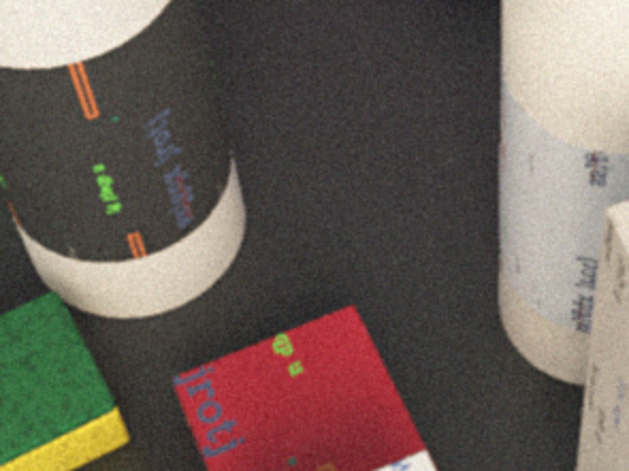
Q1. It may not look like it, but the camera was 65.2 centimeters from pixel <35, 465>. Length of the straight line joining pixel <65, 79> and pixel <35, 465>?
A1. Roughly 16.8 centimeters

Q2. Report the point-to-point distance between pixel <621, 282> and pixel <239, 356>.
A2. Roughly 25 centimeters

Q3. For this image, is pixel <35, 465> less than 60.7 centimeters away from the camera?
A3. No

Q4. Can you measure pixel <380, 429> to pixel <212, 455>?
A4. Roughly 6.6 centimeters

